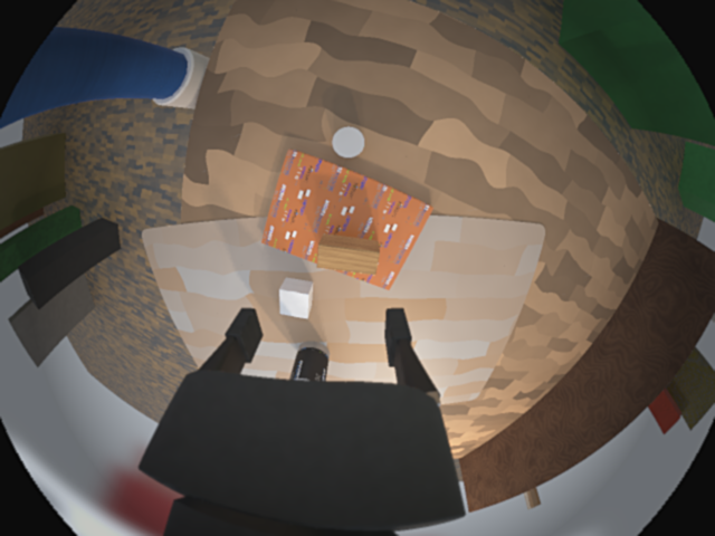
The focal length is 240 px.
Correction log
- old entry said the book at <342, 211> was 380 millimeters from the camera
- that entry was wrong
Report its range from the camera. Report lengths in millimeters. 284
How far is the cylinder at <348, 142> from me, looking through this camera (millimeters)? 233
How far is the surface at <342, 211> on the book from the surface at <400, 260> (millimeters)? 99
